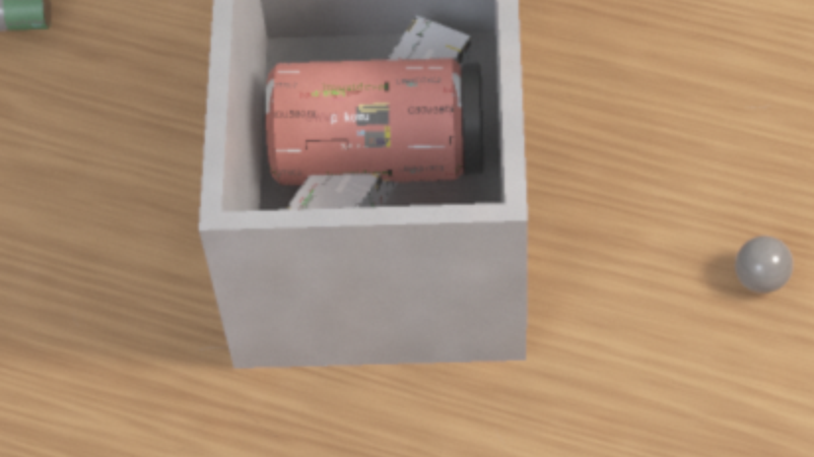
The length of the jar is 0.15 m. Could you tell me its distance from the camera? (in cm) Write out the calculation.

True size = 15.0 cm (from the question)
Edge pixels: (266, 124), (481, 118)
Size in the image = sqrt((481 - 266)^2 + (124 - 118)^2) = 215 px
Focal length: about 1940 px
Depth = focal length * true size / size in the image = 1940 * 15.0 / 215 = 135.3 cm
